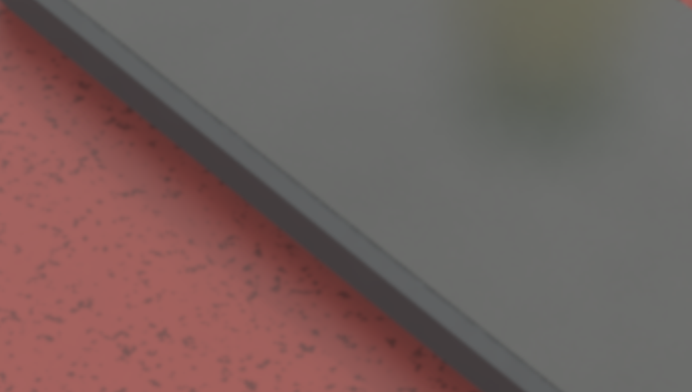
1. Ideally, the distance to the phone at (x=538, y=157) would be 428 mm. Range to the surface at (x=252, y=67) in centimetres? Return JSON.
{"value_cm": 53.4}
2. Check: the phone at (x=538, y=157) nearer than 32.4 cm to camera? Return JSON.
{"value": false}
